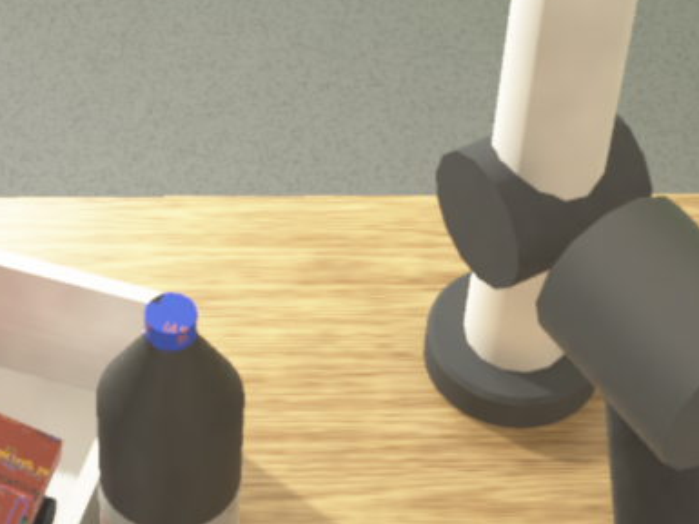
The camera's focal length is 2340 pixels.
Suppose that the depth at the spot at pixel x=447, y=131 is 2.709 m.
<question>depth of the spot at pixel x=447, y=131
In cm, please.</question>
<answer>270.9</answer>
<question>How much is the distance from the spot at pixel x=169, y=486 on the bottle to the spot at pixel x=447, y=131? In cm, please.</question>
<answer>138.2</answer>
